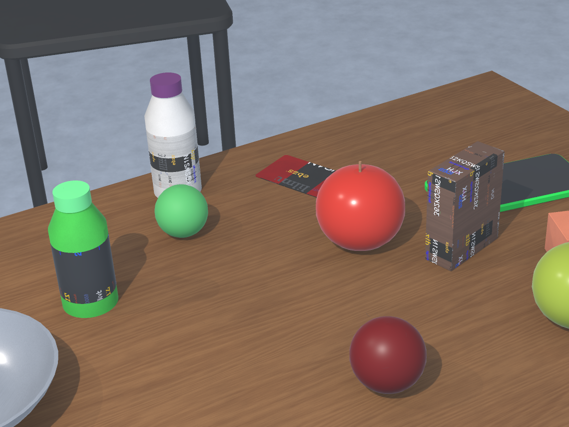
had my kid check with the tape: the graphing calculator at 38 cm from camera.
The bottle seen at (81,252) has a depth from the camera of 85 cm.
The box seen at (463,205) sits 89 cm from the camera.
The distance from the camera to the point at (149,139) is 102 cm.
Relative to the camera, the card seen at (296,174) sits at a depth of 107 cm.
